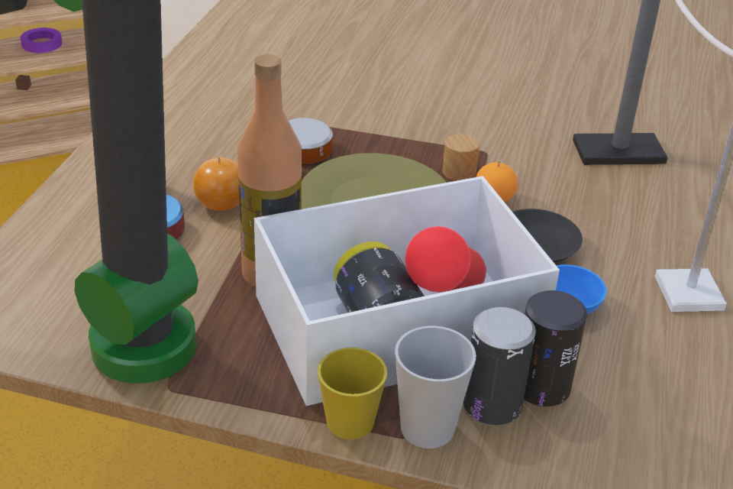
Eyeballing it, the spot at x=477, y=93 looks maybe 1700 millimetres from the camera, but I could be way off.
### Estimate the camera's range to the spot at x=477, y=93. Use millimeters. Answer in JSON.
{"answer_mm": 1780}

